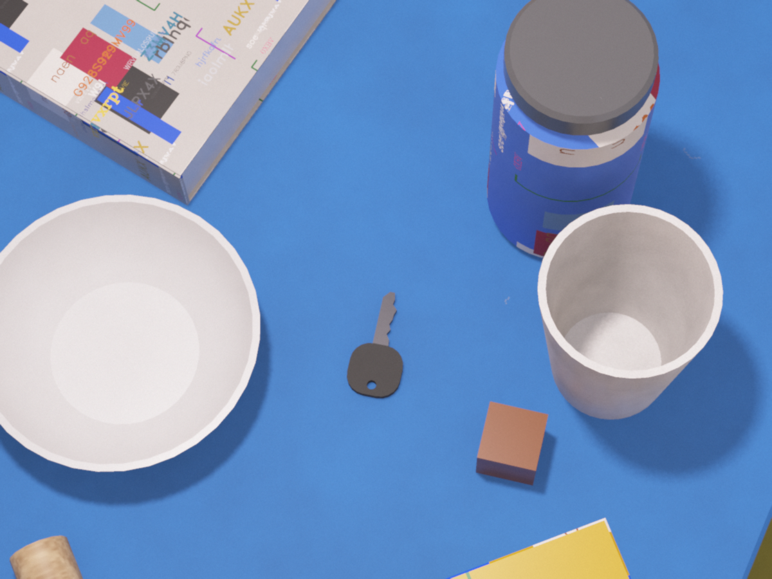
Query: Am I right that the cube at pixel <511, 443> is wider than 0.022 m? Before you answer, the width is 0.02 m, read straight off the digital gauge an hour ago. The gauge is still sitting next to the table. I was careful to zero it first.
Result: no
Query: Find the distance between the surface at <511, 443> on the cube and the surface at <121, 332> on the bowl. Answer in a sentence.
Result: The vector from the surface at <511, 443> on the cube to the surface at <121, 332> on the bowl has a length of 0.144 m.
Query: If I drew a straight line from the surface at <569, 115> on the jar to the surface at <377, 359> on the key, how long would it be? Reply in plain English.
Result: Straight-line distance, the surface at <569, 115> on the jar to the surface at <377, 359> on the key: 0.137 m.
